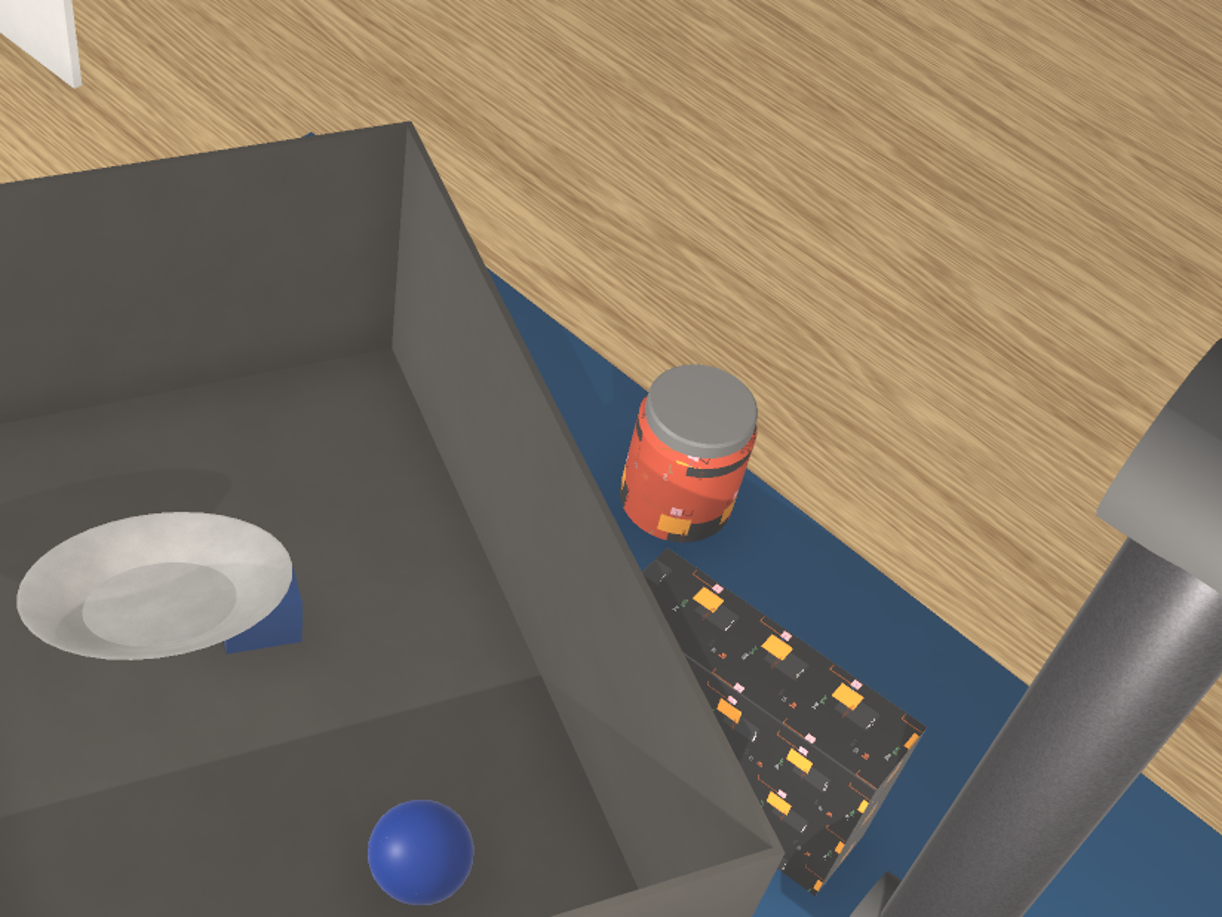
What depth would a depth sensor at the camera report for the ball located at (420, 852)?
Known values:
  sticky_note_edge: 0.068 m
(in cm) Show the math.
Real size ≈ 6.4 cm
Endpoints: (368, 852), (472, 852)
Apparent size = 472 - 368 = 104 px
Focal length ≈ 1690 px
Distance = focal length · real size / apparent size = 1690 · 6.4 / 104 = 104.0 cm
